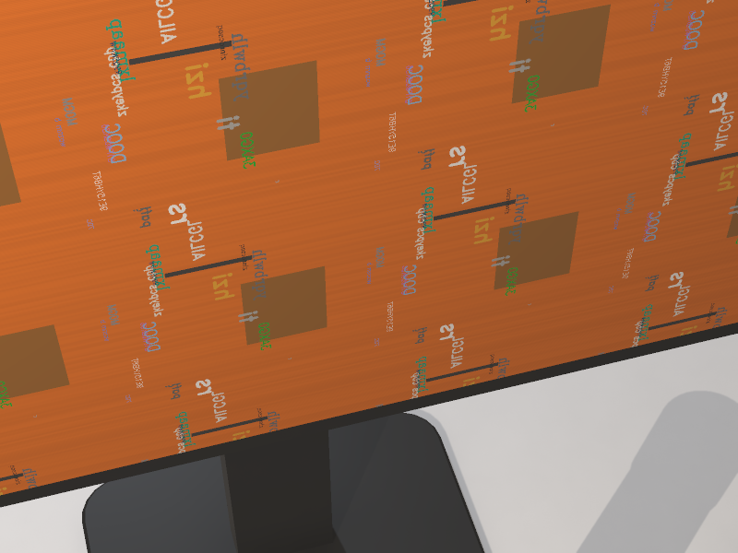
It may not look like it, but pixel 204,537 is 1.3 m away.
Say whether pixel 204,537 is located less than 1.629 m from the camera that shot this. yep
